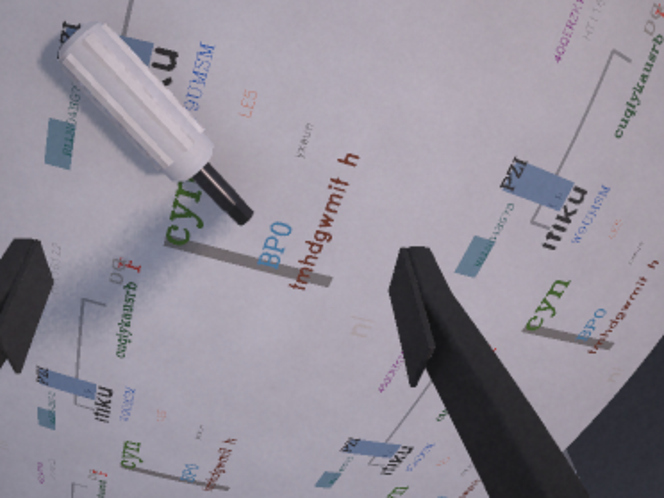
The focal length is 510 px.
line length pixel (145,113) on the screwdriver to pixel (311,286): 12.1 cm.
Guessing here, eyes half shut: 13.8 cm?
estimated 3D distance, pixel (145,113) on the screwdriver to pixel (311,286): 12.1 cm.
